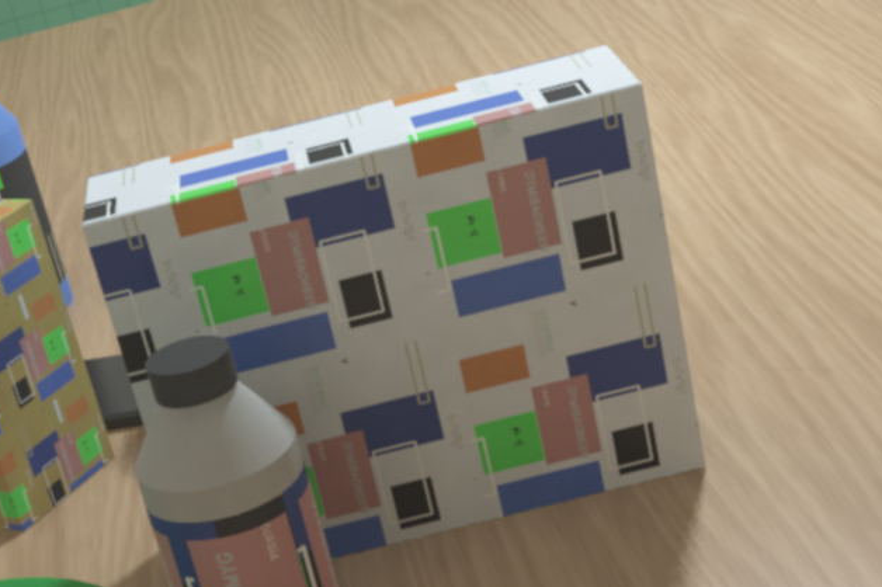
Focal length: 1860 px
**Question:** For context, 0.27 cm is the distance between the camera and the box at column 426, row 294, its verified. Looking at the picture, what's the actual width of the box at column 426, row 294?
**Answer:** Approximately 20.9 cm.

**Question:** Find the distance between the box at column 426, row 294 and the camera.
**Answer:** It looks closer to 69.8 cm, so I'd double-check that 0.27 cm.

